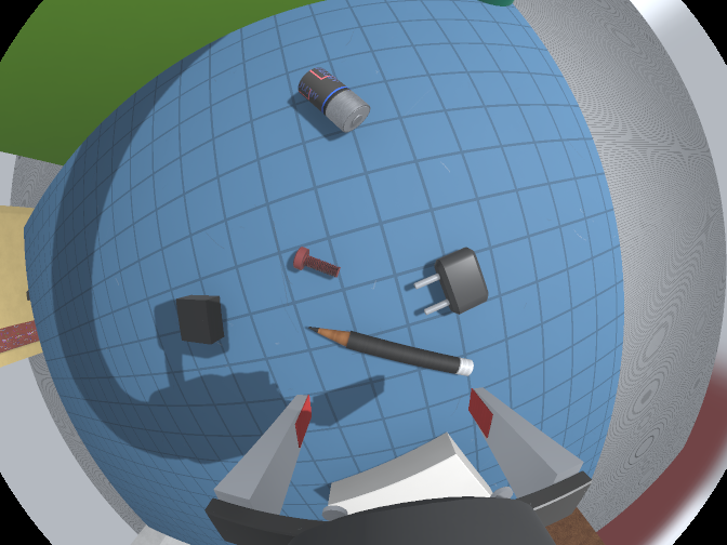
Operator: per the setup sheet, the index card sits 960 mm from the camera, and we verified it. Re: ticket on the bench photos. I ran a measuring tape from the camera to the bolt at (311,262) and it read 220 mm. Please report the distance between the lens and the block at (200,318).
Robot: approximately 214 mm
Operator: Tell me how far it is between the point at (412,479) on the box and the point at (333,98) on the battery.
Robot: approximately 378 mm
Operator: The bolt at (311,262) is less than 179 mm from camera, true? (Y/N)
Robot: N
